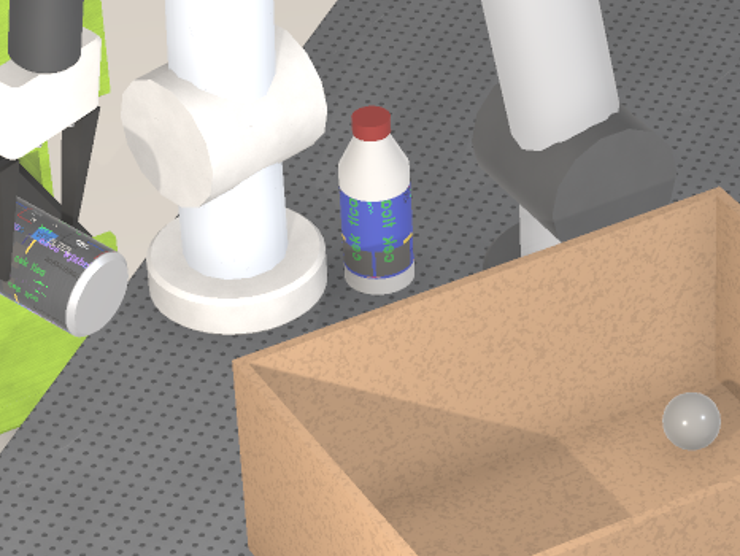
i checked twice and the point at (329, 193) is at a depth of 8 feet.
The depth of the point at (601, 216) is 7 feet.
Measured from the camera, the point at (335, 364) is 7 feet away.
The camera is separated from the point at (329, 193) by 8 feet.
